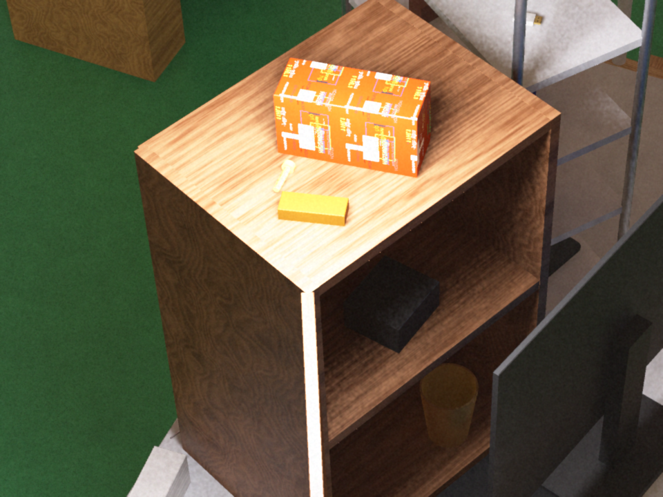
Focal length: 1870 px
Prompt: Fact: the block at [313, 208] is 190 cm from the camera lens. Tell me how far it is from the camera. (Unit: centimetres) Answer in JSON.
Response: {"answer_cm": 190}

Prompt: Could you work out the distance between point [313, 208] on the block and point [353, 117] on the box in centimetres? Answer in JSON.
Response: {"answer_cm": 10}

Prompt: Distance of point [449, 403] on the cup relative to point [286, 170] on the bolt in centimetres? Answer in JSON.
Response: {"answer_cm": 55}

